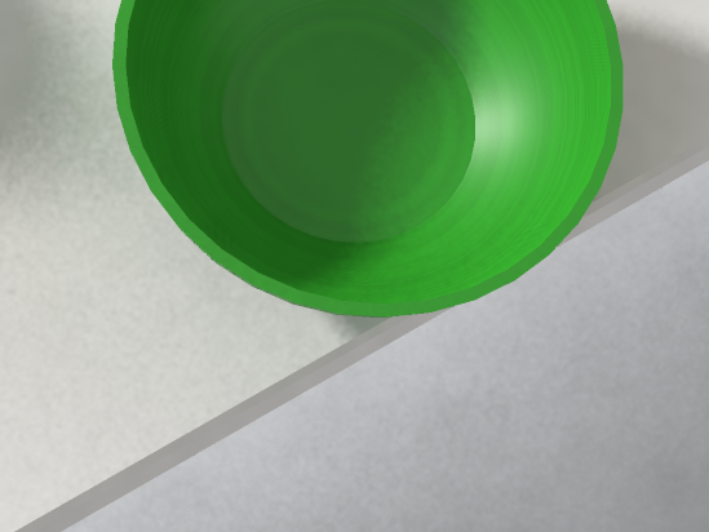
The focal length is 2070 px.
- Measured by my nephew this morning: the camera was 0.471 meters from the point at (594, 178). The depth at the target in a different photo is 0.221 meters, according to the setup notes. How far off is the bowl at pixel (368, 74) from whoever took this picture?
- 0.51 meters
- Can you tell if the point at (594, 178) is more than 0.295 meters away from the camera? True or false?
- true
